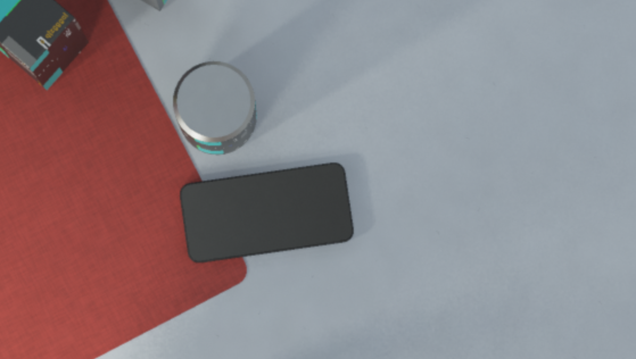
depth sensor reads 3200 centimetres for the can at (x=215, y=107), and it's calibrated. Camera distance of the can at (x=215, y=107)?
About 203 centimetres, going by the photo. Is 3200 centimetres a typo?
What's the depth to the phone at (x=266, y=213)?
212 centimetres.
